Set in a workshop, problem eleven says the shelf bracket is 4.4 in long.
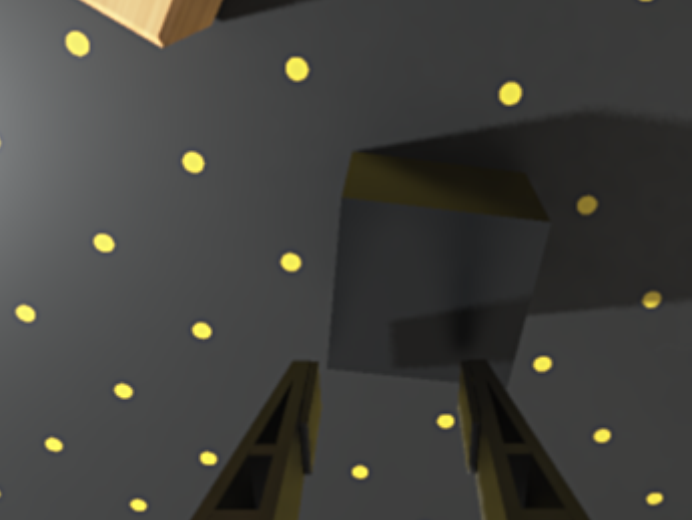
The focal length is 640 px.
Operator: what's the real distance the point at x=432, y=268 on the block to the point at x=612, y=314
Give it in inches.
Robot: 2.6 in.
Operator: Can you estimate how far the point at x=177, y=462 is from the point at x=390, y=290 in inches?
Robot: 4.2 in.
